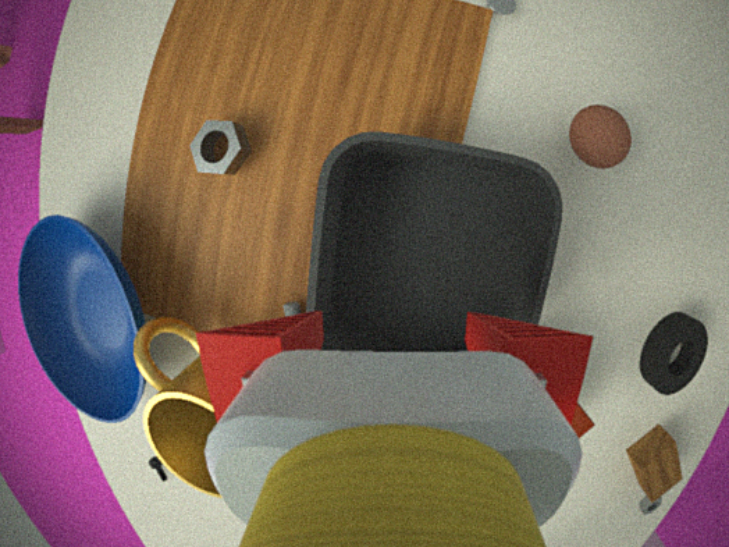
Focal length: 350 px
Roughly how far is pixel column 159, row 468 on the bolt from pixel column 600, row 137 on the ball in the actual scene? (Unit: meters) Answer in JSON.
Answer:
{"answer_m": 0.448}
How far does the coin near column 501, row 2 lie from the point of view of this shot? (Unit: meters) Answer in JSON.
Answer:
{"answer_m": 0.162}
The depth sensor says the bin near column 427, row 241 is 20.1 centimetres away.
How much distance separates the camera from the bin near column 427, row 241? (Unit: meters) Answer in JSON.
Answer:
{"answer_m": 0.201}
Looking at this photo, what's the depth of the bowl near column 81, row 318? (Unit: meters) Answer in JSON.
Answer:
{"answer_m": 0.243}
